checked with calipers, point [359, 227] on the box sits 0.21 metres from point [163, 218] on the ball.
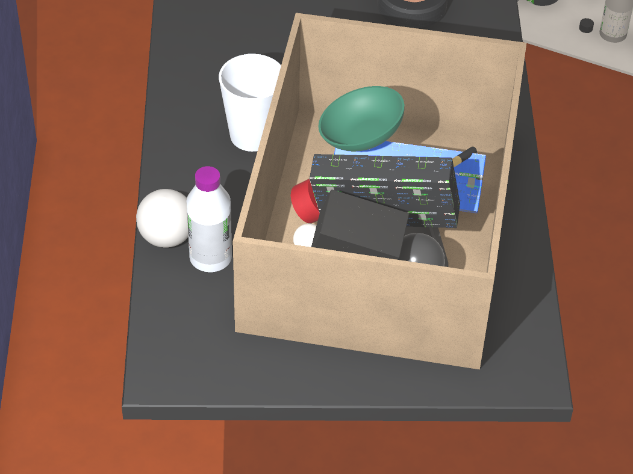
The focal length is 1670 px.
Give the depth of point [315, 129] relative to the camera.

1.8 metres.

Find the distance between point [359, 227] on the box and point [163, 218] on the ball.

0.21 metres.

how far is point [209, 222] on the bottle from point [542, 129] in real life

1.25 metres.

